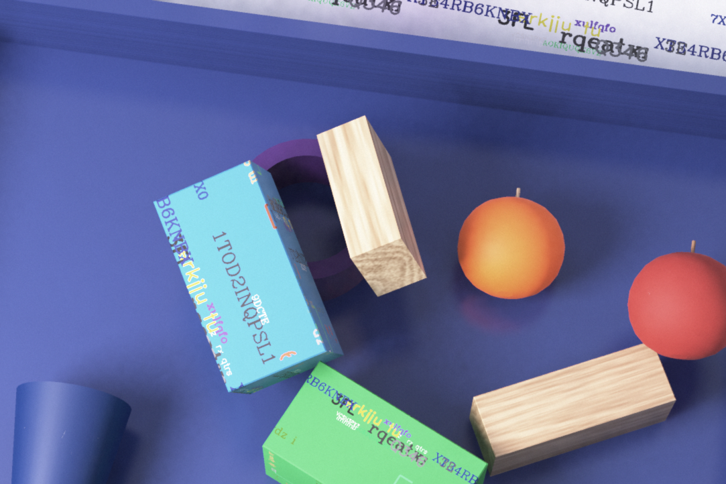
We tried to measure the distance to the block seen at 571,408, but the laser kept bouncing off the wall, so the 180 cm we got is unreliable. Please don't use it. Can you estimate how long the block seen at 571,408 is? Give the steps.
Depth: about 140.0 cm
Endpoints: (476, 438), (667, 377)
Apparent size = sqrt((667 - 476)^2 + (438 - 377)^2) = 201 px
Focal length: about 2170 px
Actual size = depth * apparent size / focal length = 140.0 * 201 / 2170 = 13.0 cm
